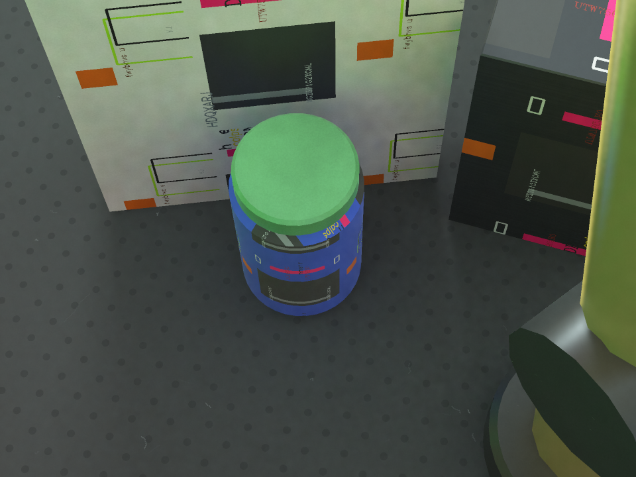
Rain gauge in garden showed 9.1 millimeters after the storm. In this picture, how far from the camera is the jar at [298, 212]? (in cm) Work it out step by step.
Real size ≈ 6.6 cm
Edge pixels: (232, 214), (362, 214)
Size in pixels = 362 - 232 = 130 px
Focal length ≈ 1150 px
Depth = focal length * real size / size in pixels = 1150 * 6.6 / 130 = 58.4 cm
